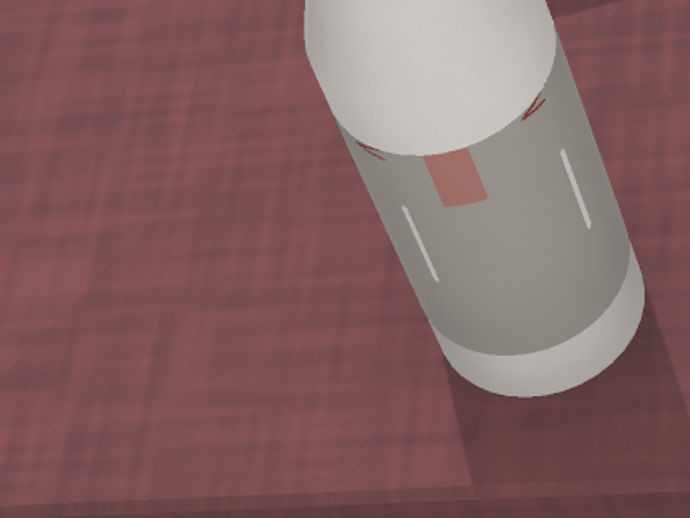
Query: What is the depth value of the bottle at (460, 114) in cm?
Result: 49.8 cm.
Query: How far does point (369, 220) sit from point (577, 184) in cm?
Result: 8.4 cm.
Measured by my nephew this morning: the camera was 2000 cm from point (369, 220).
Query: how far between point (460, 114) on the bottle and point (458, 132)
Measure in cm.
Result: 0.4 cm.
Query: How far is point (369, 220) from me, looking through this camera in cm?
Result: Roughly 60.5 cm. The 2000 cm figure must have the wrong number or unit.
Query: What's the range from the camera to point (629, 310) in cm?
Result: 56.4 cm.
